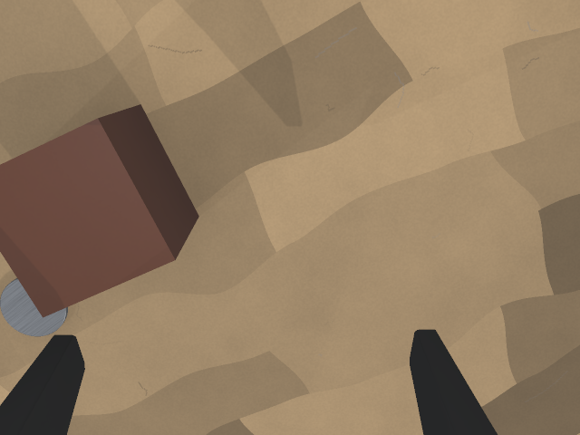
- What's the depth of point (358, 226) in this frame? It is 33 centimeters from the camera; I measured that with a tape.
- 33 centimeters
